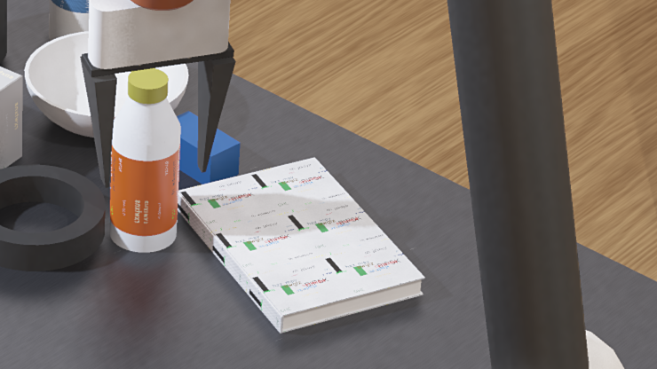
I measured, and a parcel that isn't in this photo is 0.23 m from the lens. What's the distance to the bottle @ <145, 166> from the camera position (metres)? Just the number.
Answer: 2.26
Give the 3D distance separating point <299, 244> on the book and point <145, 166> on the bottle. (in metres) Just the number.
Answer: 0.13
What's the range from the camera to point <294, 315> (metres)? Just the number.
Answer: 2.23
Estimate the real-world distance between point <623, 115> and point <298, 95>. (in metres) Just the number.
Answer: 0.41
